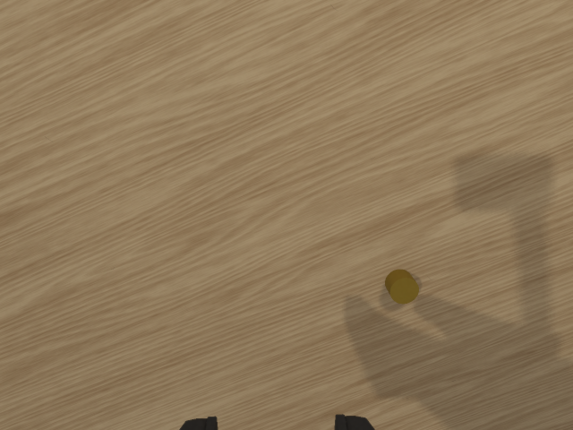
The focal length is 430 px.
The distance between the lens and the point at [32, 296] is 239mm.
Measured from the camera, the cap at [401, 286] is 233mm away.
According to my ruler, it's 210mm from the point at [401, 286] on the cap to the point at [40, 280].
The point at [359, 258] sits 253mm from the camera.
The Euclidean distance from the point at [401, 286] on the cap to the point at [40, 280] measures 210mm.
